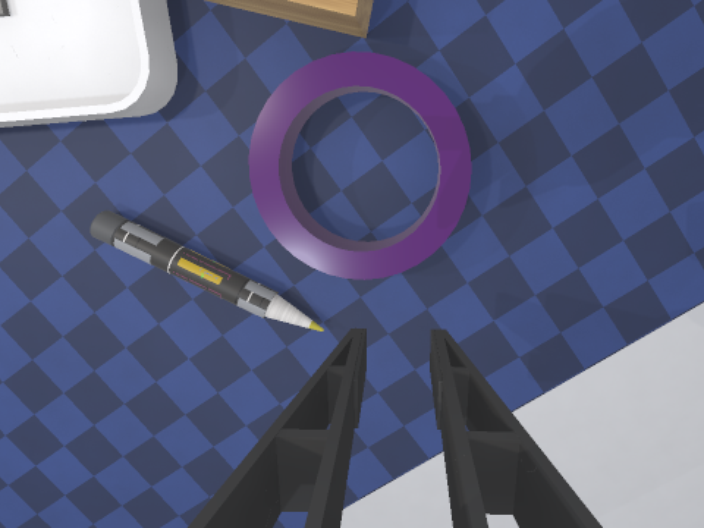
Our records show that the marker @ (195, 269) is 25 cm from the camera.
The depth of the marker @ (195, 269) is 25 cm.
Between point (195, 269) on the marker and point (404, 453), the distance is 15.9 cm.
